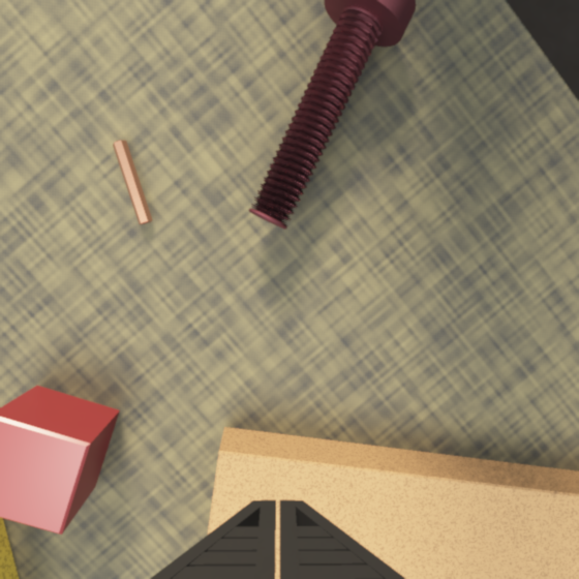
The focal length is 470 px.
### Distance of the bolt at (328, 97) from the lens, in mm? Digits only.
203

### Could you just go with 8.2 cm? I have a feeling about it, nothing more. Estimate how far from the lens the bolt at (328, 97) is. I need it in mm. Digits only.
203

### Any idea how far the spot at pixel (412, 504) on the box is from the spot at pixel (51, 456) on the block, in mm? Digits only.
160

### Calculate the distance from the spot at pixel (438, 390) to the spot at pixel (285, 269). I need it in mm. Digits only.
101

